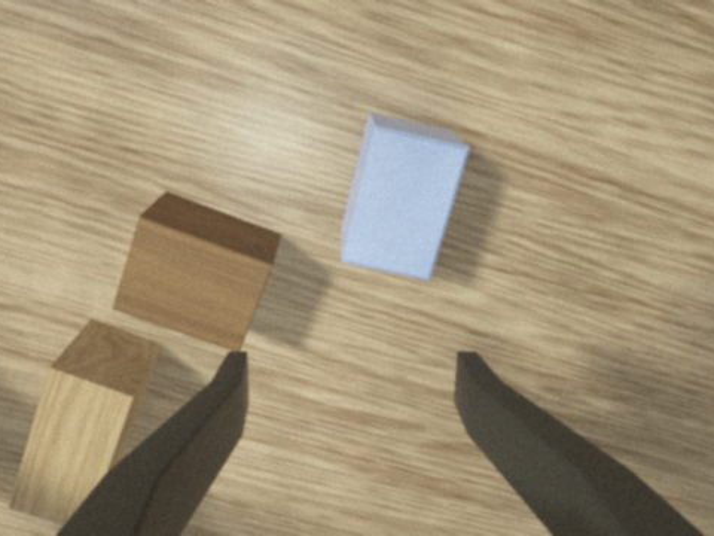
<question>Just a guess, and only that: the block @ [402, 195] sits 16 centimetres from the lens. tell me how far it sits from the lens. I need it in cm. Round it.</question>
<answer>25 centimetres.</answer>
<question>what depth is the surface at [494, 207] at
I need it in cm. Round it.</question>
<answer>30 centimetres.</answer>
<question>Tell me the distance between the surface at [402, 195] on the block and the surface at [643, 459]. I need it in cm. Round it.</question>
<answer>22 centimetres.</answer>
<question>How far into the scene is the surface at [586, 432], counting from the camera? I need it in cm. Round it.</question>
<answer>35 centimetres.</answer>
